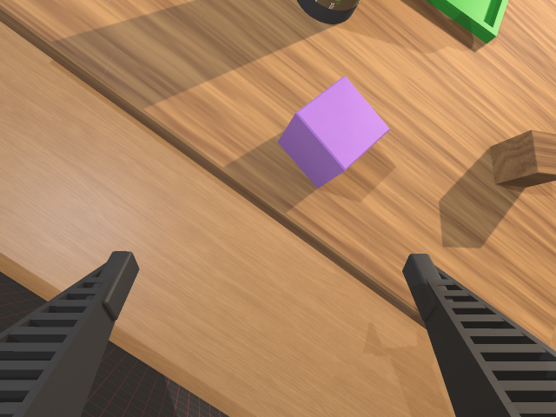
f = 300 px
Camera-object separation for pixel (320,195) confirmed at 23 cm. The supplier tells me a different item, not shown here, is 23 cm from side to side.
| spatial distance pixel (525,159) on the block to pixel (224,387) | 76.7 cm |
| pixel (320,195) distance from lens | 23 cm |
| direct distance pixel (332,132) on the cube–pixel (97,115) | 80.3 cm |
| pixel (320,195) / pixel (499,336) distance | 16.3 cm |
